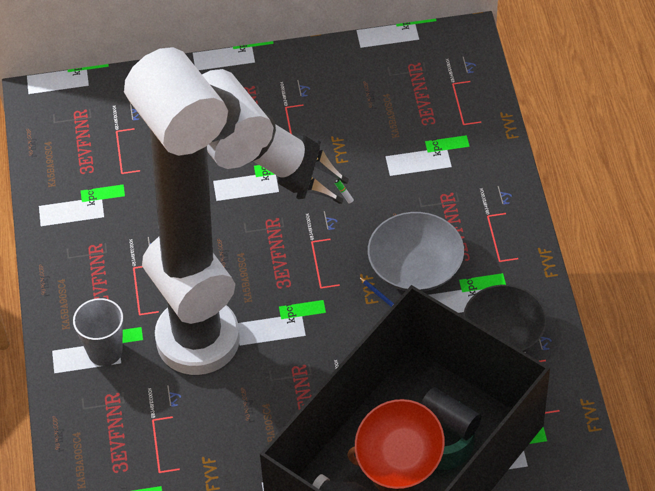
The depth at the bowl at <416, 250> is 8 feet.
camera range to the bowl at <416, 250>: 8 feet
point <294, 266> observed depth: 8 feet
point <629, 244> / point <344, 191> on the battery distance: 3 feet
